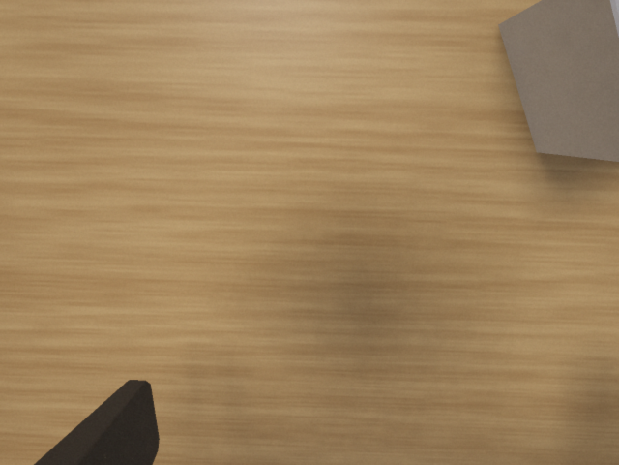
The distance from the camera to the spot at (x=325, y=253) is 103 mm.
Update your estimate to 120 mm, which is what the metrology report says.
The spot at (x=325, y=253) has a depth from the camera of 120 mm.
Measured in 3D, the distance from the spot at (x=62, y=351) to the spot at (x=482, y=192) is 143 mm.
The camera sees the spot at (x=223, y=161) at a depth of 113 mm.
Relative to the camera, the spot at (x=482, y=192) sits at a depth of 114 mm.
